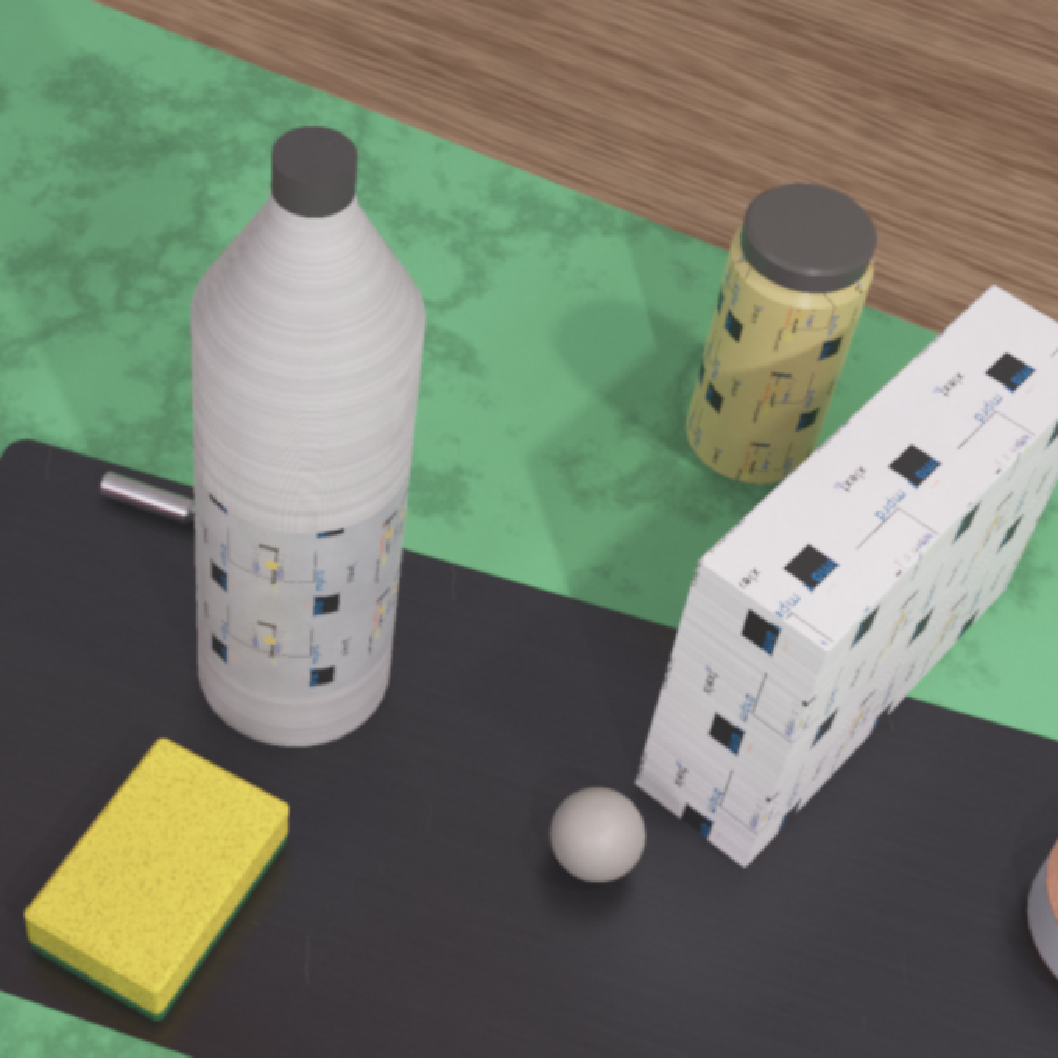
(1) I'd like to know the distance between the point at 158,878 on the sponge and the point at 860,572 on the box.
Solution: 12.1 in
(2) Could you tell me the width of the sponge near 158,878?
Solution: 2.8 in
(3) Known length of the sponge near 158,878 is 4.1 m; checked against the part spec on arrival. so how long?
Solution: 4.1 m can't be right. It looks like about 4.1 in.
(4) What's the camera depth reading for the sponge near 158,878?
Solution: 34.2 in
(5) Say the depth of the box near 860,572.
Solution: 31.9 in
